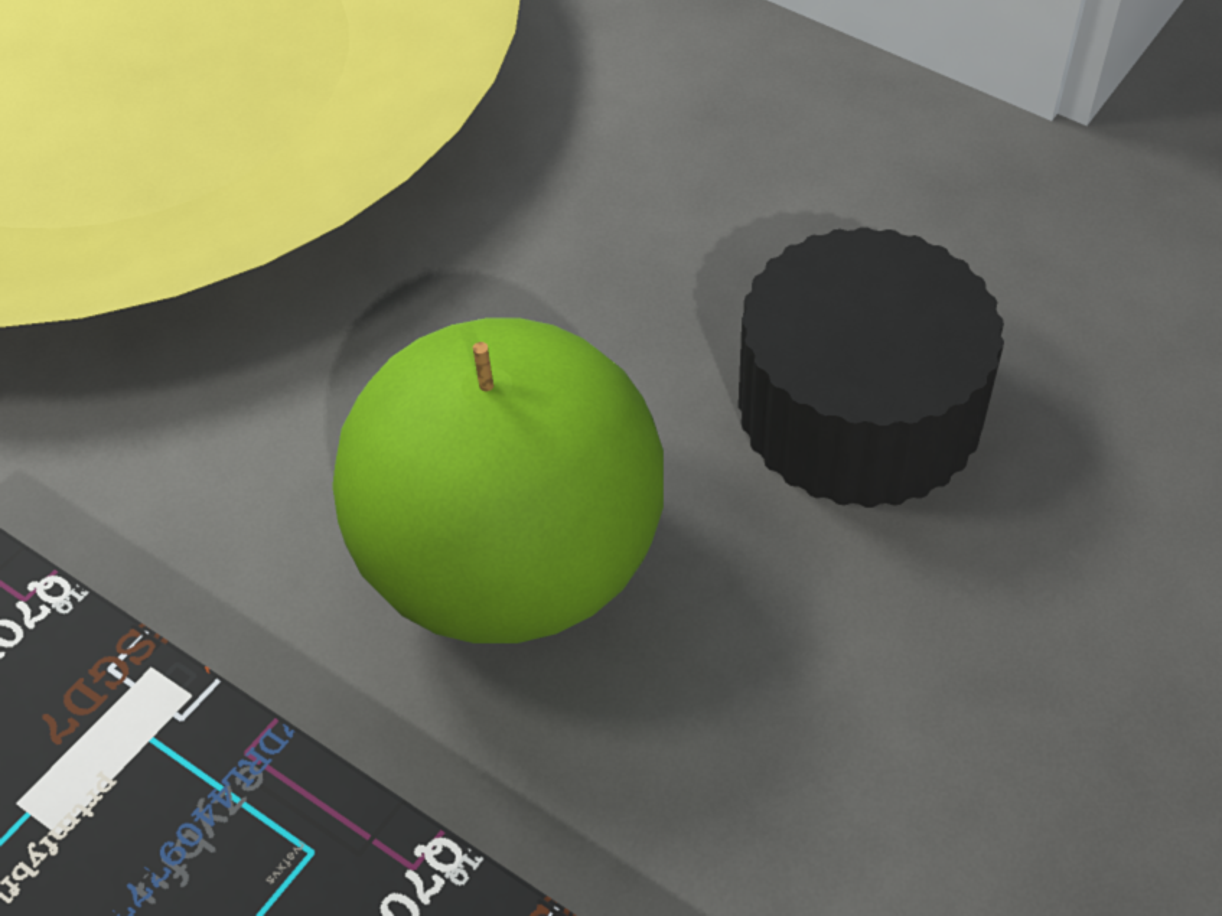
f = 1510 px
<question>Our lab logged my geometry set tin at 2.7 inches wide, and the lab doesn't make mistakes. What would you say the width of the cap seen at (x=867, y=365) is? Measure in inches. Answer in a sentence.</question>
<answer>The width of the cap seen at (x=867, y=365) is 2 inches.</answer>
